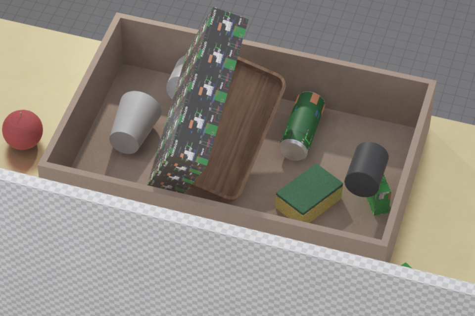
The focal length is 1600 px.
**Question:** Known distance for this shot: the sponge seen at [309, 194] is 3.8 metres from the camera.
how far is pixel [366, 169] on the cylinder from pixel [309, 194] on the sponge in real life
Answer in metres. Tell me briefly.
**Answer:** Pixel [309, 194] on the sponge and pixel [366, 169] on the cylinder are 0.17 metres apart.

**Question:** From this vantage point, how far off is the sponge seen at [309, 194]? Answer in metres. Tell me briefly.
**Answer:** The camera sees the sponge seen at [309, 194] at a depth of 3.8 metres.

